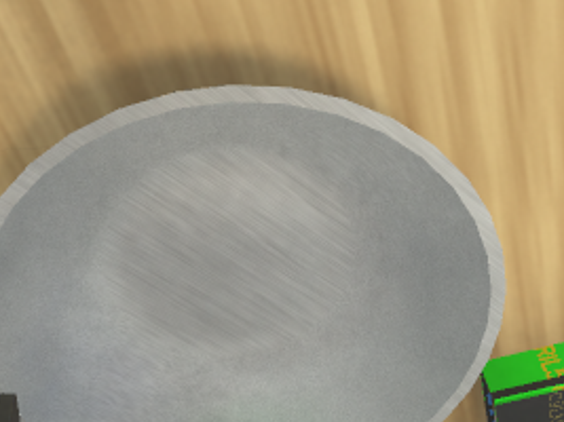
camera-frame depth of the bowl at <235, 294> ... 21 centimetres
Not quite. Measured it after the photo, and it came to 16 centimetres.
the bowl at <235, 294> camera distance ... 16 centimetres
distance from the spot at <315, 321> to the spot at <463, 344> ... 3 centimetres
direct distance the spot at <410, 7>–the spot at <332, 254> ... 4 centimetres
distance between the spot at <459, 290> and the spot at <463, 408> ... 5 centimetres
